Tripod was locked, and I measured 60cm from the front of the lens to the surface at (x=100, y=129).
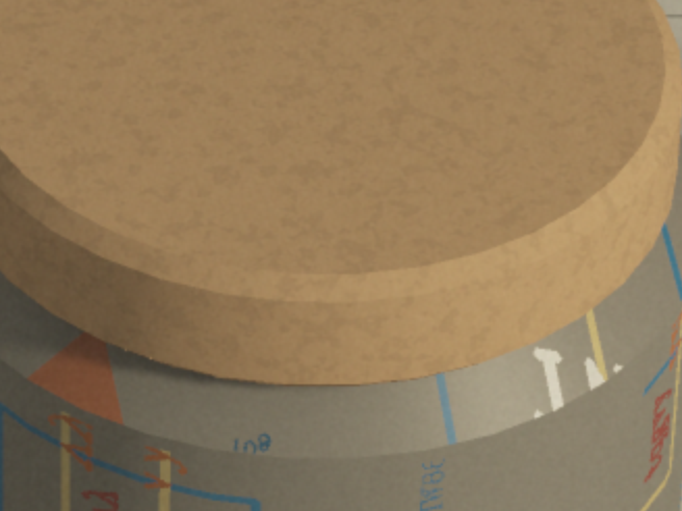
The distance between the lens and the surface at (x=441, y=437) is 59.4cm.
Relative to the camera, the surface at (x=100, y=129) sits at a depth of 60cm.
